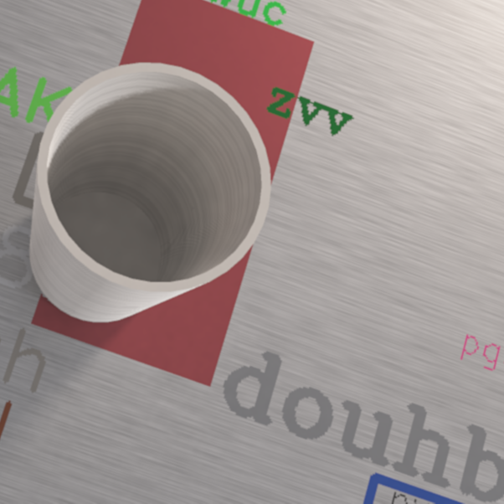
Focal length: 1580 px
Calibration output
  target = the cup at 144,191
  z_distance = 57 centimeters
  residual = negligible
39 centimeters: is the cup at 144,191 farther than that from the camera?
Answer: yes
